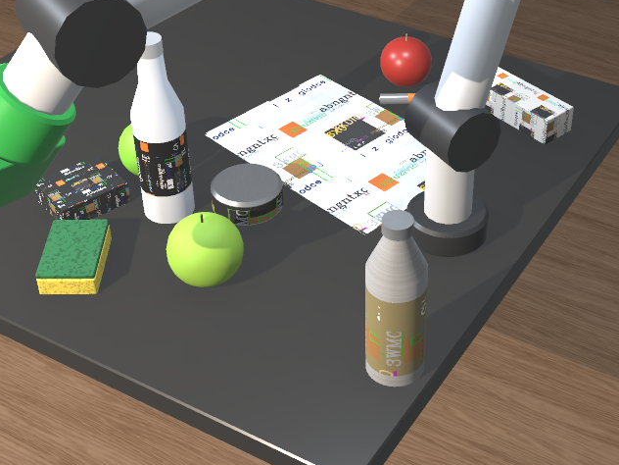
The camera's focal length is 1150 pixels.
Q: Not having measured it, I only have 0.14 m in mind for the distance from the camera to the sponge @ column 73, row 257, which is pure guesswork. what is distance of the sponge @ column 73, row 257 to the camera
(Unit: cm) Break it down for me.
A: Physical size ≈ 7.1 cm
Endpoints: (41, 257), (106, 257)
Apparent size = 106 − 41 = 65 px
Depth = focal length × physical size / apparent size = 1150 × 7.1 / 65 = 125.6 cm
